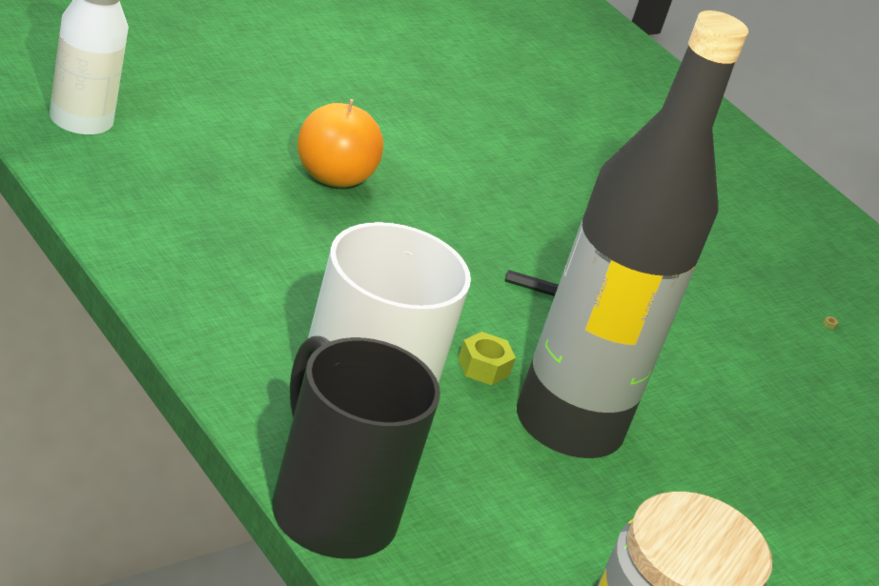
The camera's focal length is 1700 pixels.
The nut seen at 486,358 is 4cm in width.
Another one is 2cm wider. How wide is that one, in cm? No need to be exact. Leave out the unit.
6
